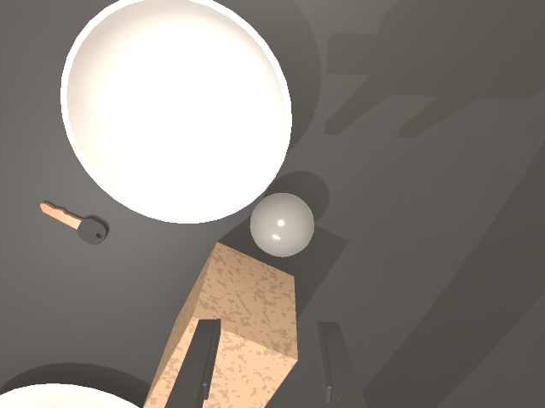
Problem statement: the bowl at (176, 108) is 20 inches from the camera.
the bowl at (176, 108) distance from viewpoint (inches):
20
